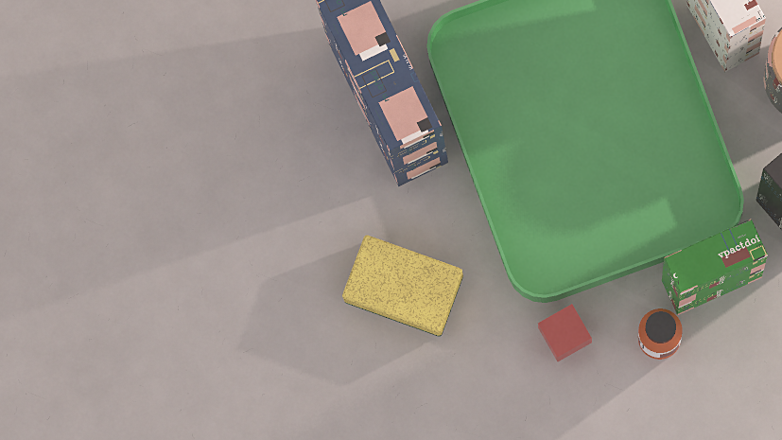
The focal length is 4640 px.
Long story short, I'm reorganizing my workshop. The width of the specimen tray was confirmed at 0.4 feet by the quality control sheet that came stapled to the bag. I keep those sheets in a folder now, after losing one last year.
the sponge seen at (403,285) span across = 0.2 feet
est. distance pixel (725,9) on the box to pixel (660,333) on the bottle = 1.1 feet
